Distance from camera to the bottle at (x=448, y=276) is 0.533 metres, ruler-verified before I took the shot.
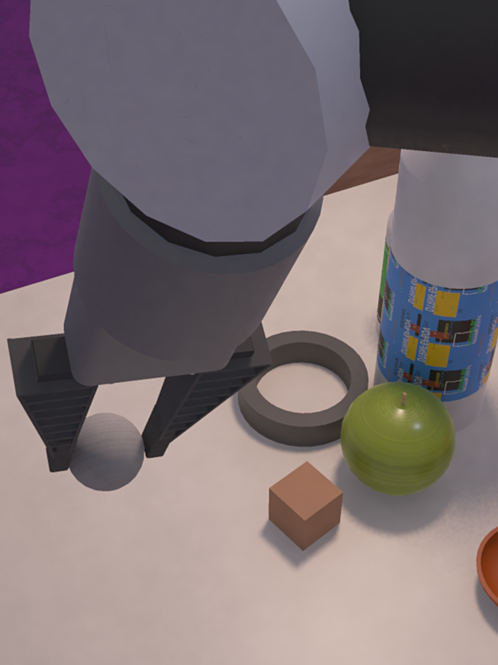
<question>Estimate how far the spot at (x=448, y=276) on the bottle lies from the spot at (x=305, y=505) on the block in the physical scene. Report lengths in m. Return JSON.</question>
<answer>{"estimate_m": 0.136}</answer>
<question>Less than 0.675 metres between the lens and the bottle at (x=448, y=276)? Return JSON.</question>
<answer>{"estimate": true}</answer>
